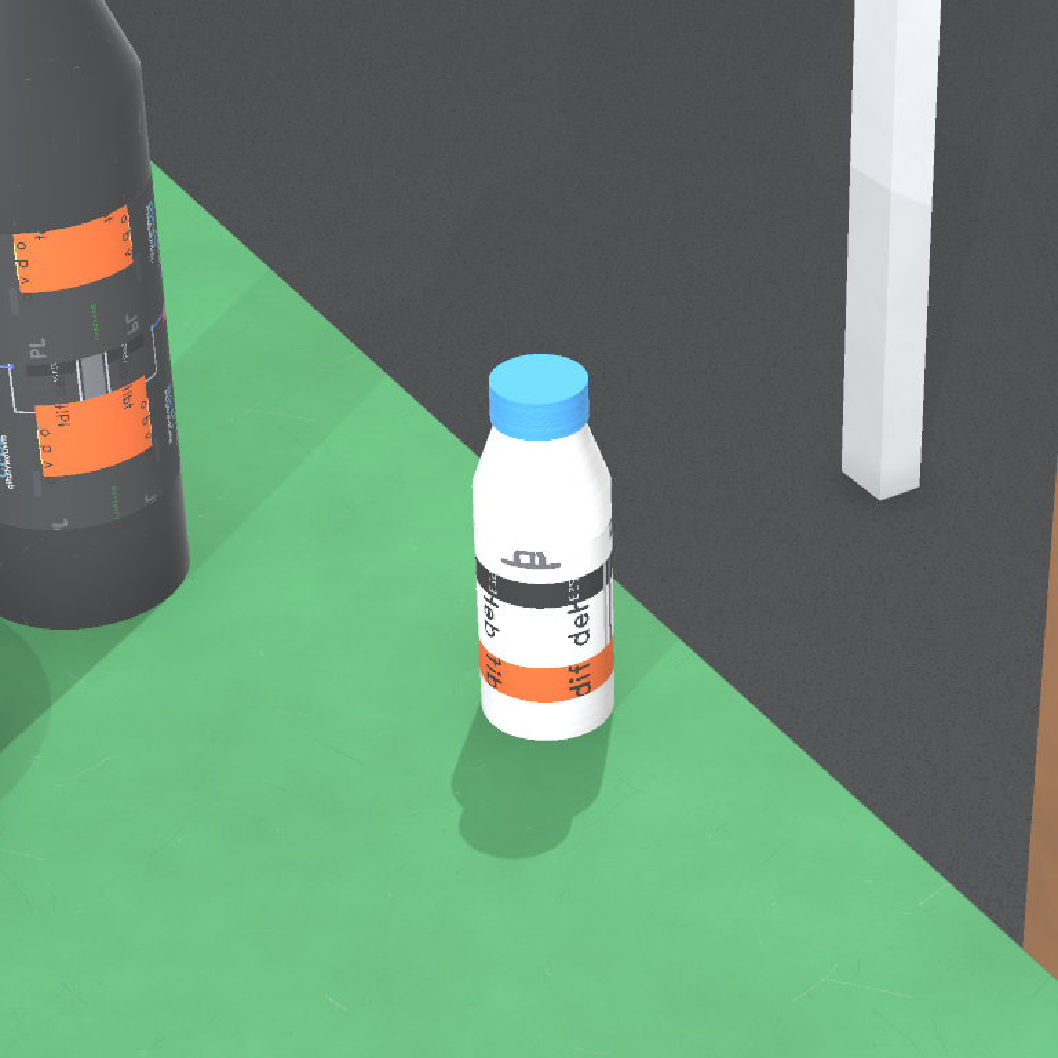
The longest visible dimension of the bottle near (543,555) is 13 cm.
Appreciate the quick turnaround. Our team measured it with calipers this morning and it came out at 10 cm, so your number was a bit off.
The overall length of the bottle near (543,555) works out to 10 cm.
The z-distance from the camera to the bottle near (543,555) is 79 cm.
